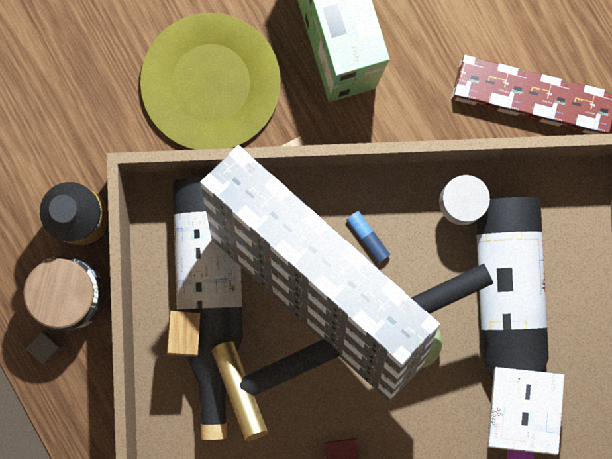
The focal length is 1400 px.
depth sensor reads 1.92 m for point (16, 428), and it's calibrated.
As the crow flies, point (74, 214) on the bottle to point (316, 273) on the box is 0.24 m.
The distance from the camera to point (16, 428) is 1.92 m.
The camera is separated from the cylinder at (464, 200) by 1.27 m.
